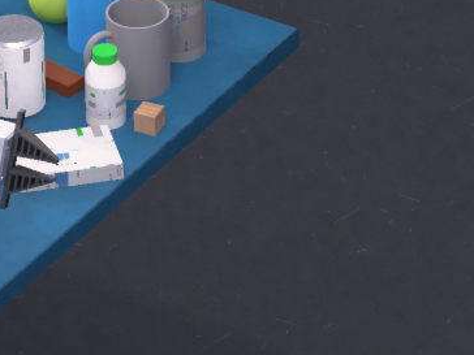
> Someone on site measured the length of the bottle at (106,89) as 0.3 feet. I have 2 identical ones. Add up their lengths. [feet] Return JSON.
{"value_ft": 0.6}
